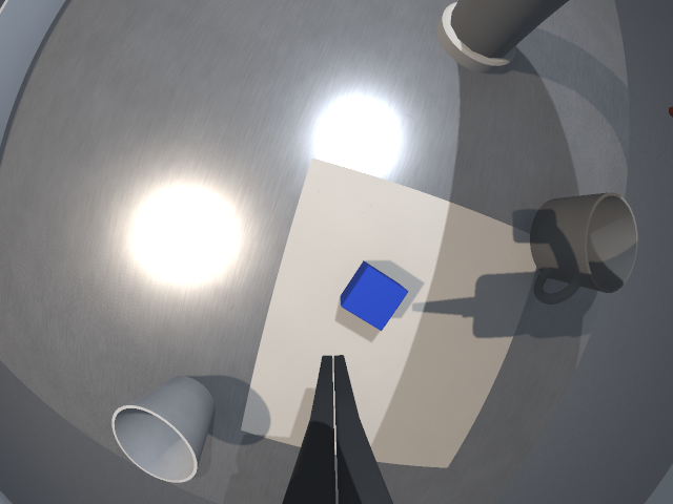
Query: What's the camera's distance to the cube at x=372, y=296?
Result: 9.1 in
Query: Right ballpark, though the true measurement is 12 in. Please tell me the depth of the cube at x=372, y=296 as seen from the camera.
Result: 12 in
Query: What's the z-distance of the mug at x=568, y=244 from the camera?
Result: 10.8 in
